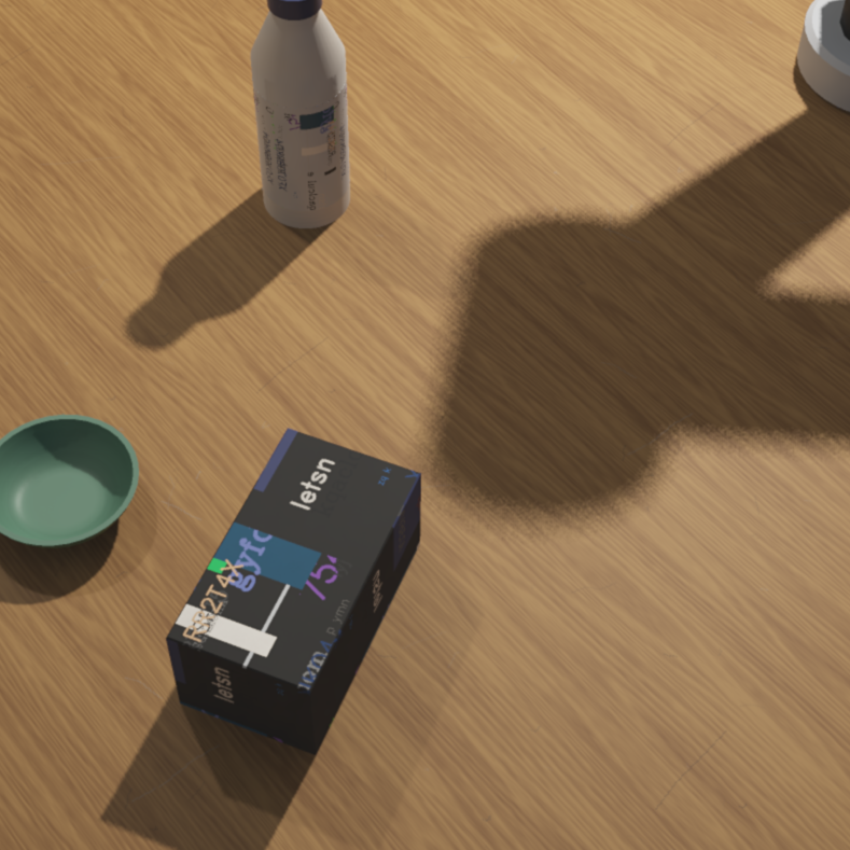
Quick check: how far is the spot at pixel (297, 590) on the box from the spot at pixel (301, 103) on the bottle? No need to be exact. Around 30 centimetres, point to point.
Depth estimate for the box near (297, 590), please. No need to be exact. Somewhere near 79 centimetres.
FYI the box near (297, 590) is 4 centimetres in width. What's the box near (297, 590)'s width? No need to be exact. 4 centimetres wide.
